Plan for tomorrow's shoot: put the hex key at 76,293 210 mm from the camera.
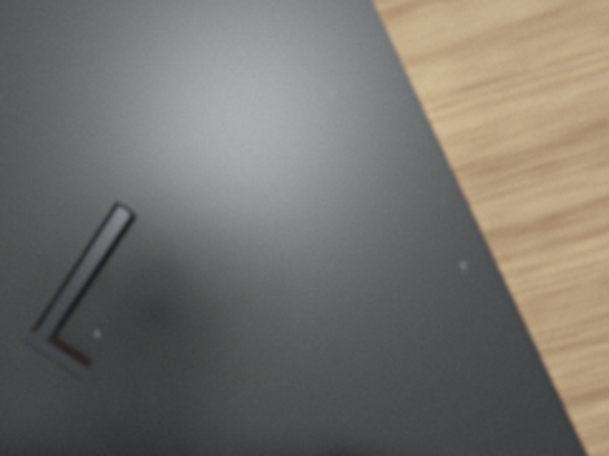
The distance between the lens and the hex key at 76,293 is 173 mm.
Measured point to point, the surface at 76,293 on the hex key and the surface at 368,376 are 105 mm apart.
